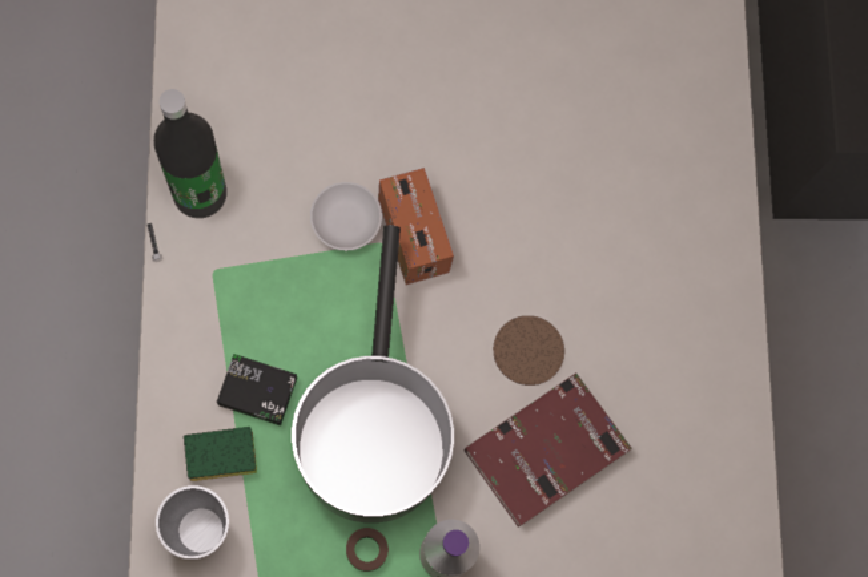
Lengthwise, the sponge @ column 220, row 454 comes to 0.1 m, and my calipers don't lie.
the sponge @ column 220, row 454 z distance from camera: 1.89 m.
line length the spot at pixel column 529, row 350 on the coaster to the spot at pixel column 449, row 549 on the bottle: 0.39 m.
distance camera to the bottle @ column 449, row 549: 1.69 m.
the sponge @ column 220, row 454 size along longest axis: 0.1 m.
